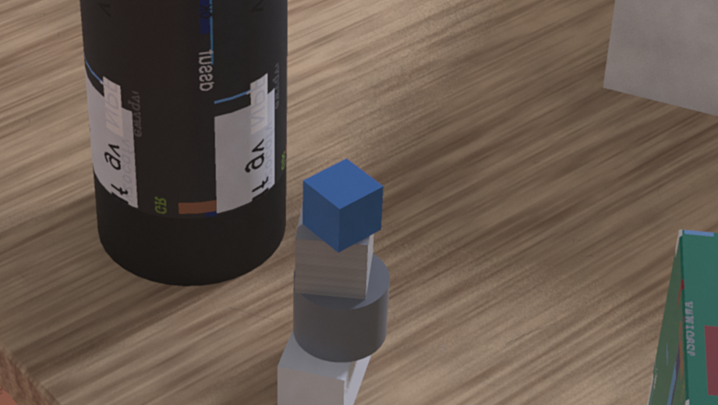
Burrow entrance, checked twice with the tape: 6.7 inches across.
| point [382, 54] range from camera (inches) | 38.1 |
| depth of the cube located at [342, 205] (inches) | 27.5 |
